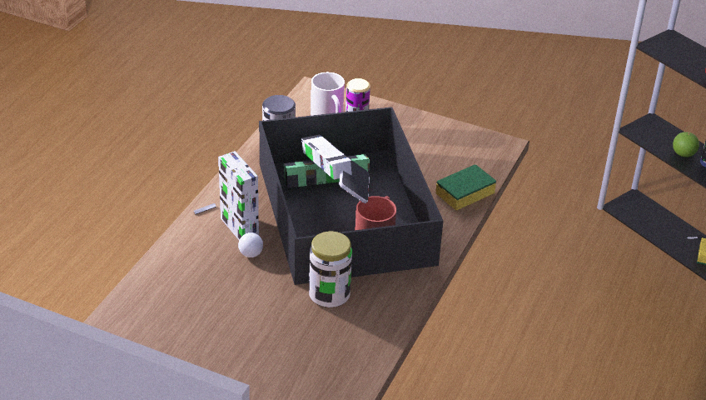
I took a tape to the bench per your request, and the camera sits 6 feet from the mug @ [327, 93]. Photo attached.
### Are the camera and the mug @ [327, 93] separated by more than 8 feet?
Nope.

